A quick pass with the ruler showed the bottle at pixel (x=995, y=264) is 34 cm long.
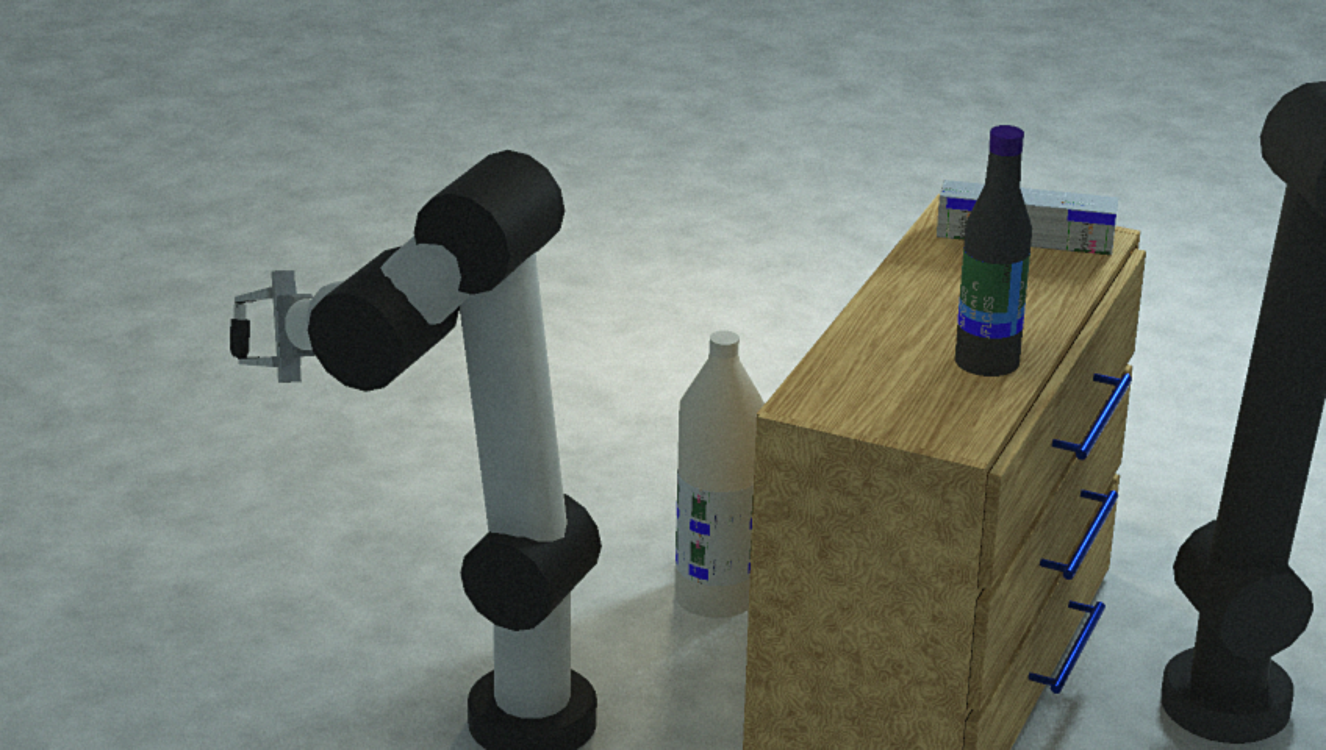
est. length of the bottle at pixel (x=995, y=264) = 34 cm
